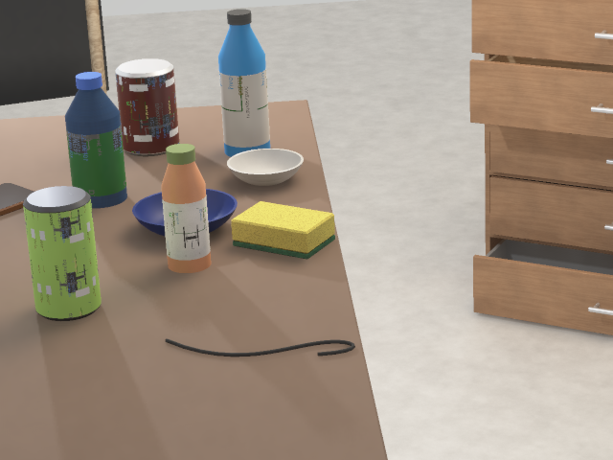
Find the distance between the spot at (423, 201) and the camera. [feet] 14.1 ft
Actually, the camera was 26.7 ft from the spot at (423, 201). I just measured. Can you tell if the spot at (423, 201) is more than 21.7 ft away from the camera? yes
